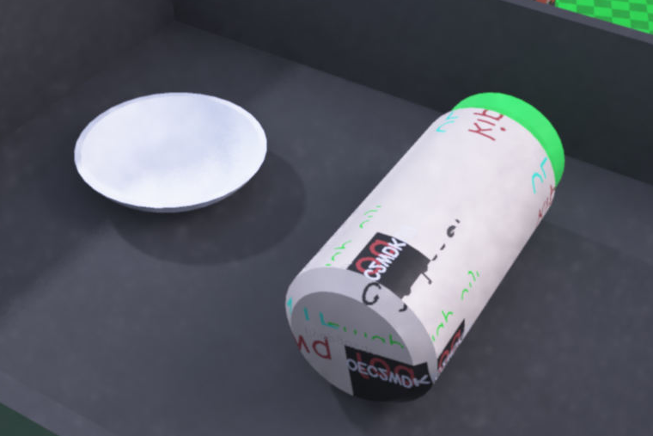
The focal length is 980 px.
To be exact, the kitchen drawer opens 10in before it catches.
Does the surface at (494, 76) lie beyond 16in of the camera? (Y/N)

Y.

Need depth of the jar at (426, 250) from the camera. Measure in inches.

About 14in.

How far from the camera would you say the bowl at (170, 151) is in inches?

About 19in.

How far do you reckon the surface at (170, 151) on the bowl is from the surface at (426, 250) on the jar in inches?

About 7in.

